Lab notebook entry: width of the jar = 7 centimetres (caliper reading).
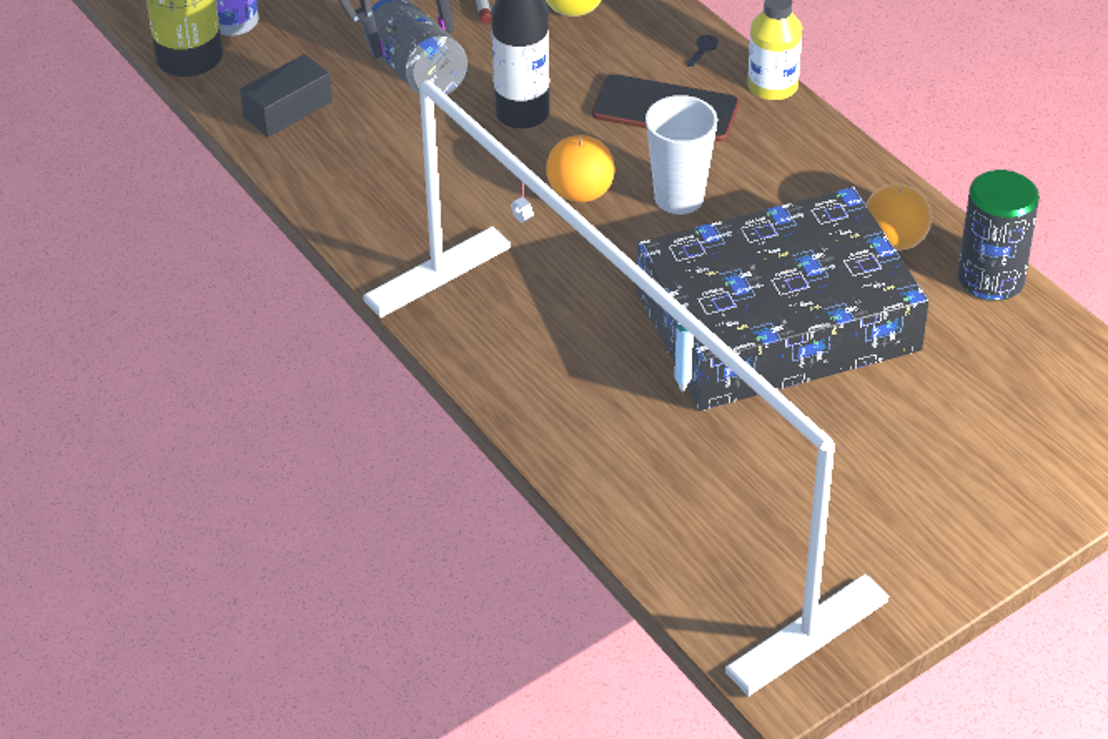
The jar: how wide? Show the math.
Actual size ≈ 7.0 cm, as given
Answer: 7.0 cm
